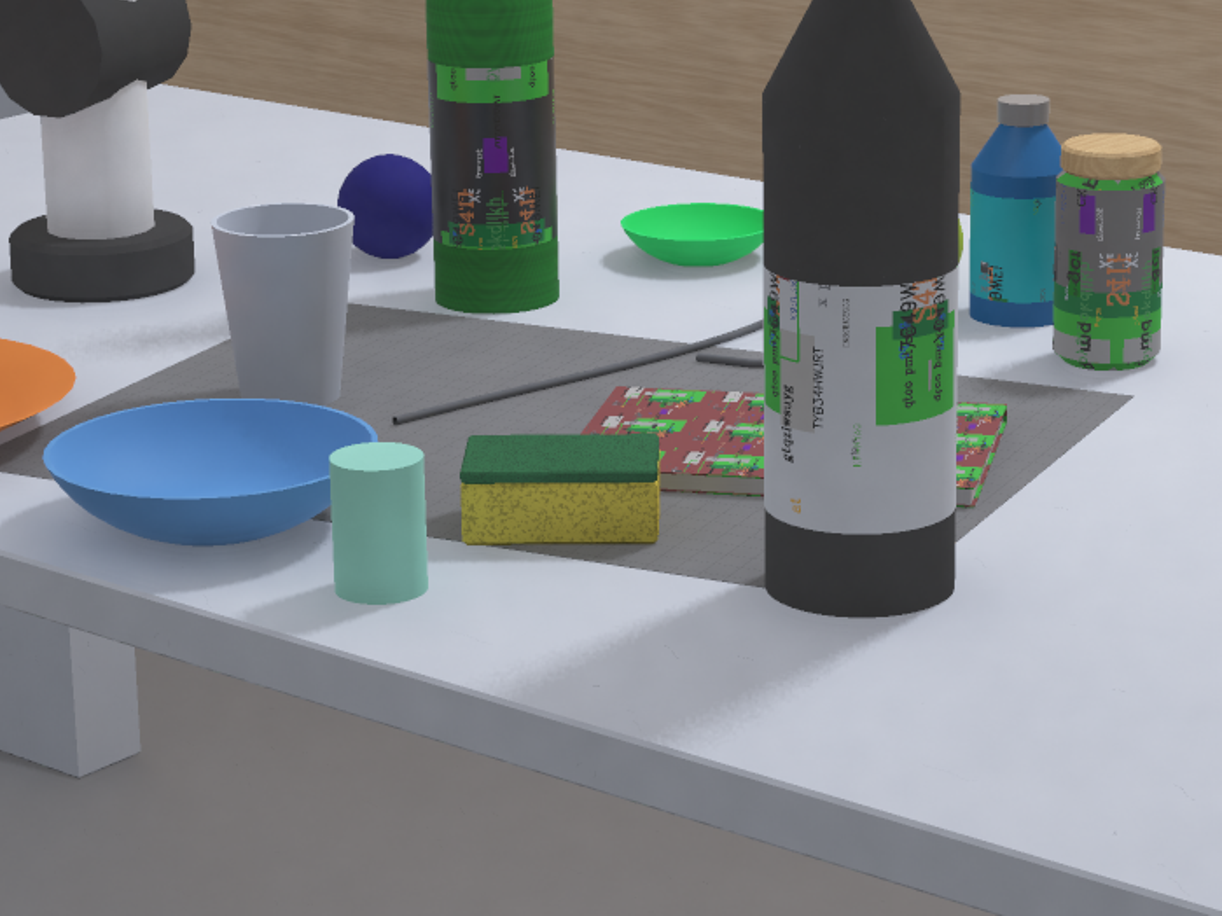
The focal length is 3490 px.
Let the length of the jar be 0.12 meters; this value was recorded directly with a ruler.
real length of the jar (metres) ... 0.12
